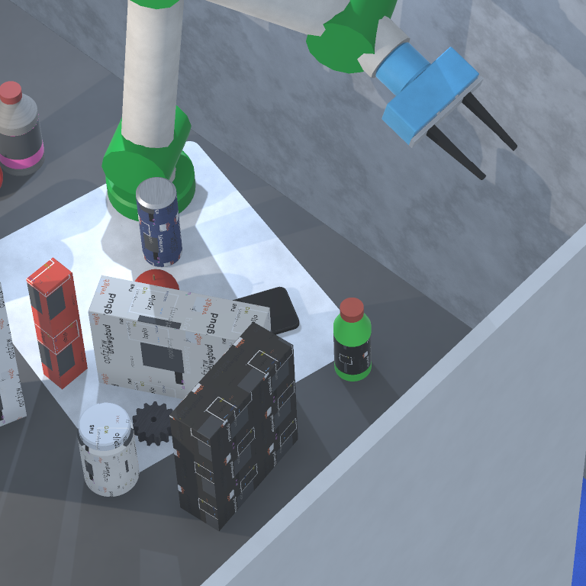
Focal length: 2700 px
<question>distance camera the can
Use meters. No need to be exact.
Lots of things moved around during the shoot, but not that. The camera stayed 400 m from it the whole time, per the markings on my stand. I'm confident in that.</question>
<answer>Roughly 3.5 m. The 400 m figure must have the wrong number or unit.</answer>
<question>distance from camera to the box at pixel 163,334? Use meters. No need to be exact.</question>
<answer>Around 3.4 m.</answer>
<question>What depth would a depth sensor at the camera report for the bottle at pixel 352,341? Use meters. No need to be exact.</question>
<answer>About 3.4 m from the camera.</answer>
